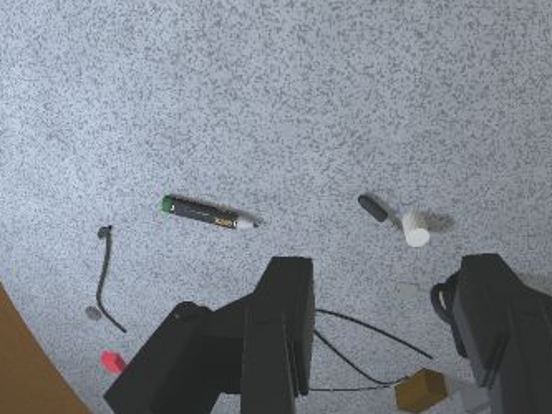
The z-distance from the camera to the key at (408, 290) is 44.6 centimetres.
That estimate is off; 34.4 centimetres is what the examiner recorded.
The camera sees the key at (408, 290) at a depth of 34.4 centimetres.
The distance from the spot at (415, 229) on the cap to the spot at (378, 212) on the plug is 3.1 centimetres.
